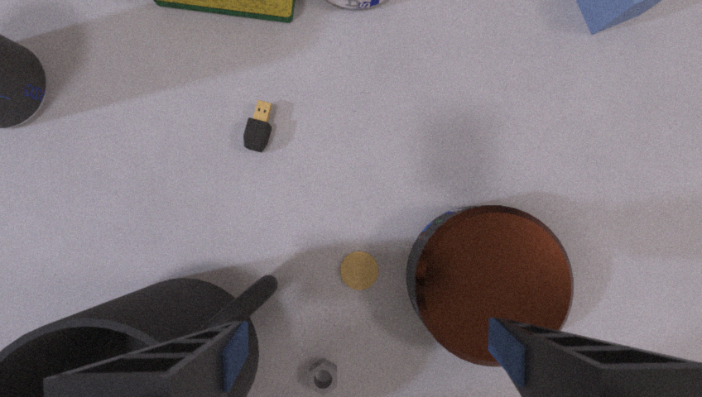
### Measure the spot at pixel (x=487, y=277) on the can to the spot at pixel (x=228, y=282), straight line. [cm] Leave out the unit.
14.8

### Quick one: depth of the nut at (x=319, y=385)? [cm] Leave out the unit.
21.1

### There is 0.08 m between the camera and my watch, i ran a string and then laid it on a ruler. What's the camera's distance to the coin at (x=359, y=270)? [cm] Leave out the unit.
21.7

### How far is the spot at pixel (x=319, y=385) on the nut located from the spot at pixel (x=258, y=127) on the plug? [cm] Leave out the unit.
15.5

